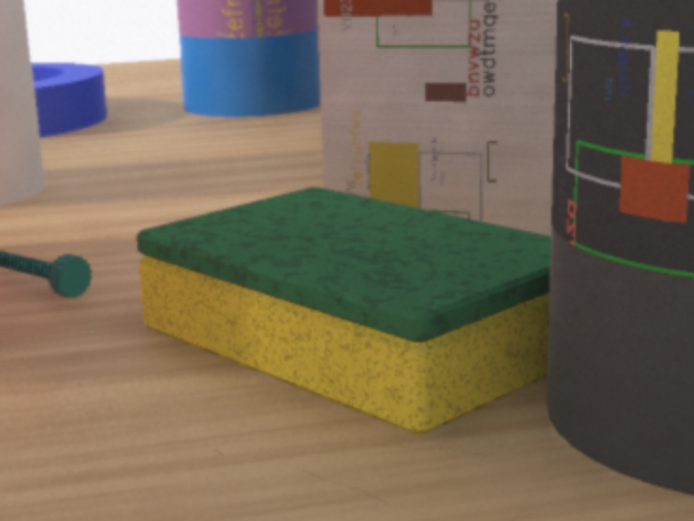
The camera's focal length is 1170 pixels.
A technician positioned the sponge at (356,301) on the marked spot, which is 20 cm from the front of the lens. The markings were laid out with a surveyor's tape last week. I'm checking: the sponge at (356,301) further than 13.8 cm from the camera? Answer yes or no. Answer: yes
